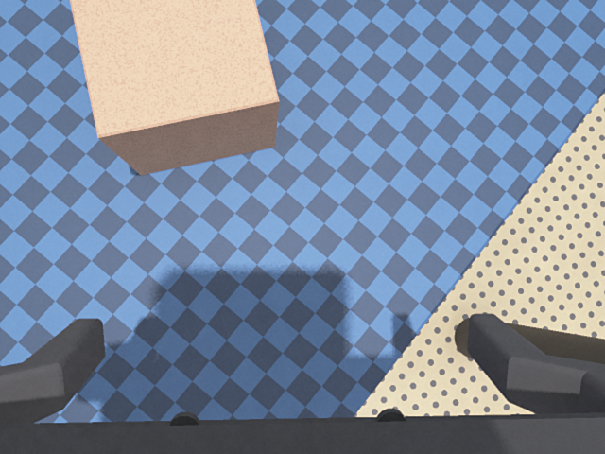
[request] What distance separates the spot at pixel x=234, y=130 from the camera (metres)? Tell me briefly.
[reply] Approximately 0.213 meters.
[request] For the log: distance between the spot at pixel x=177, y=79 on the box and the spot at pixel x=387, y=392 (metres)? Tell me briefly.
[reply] Close to 1.024 meters.
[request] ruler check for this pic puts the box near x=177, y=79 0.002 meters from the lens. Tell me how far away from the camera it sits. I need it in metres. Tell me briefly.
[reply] About 0.188 meters, going by the photo. Is 0.002 meters a typo?
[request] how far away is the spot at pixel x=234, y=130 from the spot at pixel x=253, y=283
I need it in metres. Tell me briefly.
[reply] Estimated: 0.077 meters.
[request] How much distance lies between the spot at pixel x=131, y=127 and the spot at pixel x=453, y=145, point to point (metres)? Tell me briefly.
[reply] Looks like 0.162 meters.
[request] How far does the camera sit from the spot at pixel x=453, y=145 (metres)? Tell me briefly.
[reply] About 0.264 meters from the camera.
